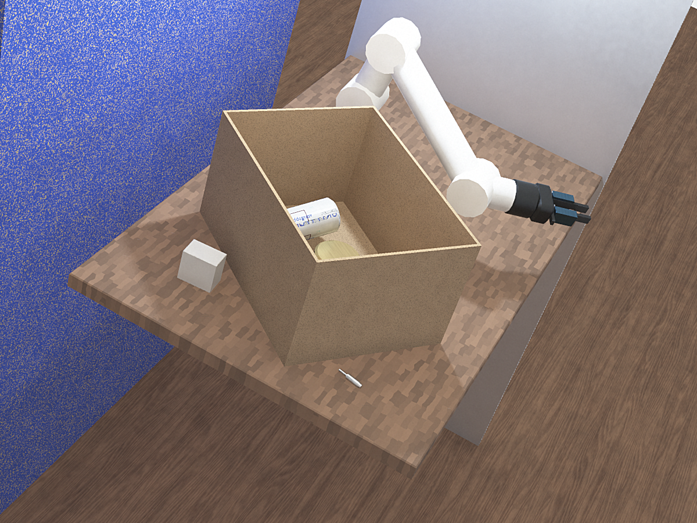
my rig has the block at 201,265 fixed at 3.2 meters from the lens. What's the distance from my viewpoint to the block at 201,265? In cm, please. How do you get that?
Distance ≈ 320.0 cm (from the question)
There's nothing to calculate: the depth is 320.0 cm.
